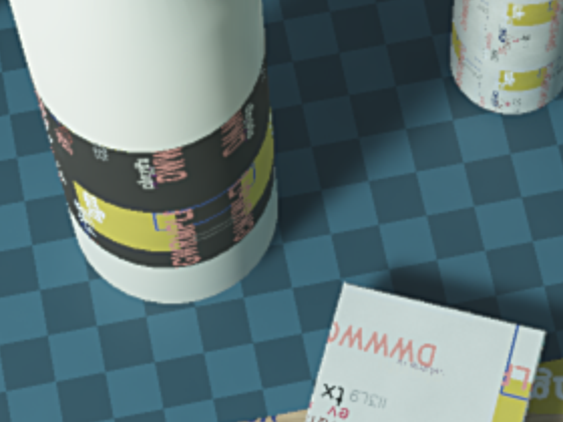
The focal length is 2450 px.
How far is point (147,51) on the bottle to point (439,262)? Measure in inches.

10.1 in.

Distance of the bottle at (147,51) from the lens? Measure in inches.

32.4 in.

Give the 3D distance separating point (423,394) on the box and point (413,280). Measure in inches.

2.6 in.

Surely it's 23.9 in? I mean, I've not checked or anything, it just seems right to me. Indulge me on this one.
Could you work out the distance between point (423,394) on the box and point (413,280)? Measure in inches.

2.6 in.

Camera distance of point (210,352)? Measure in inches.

40.5 in.

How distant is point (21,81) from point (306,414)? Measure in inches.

7.8 in.

